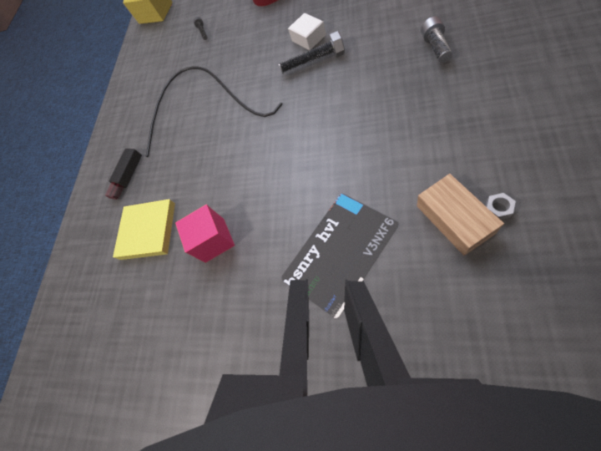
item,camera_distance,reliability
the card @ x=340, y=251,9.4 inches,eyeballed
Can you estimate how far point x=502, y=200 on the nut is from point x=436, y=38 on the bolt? Around 6.3 inches
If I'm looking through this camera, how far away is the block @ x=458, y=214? Around 8.5 inches
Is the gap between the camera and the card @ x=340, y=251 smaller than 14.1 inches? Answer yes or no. Yes
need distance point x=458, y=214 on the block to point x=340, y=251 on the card Around 3.4 inches
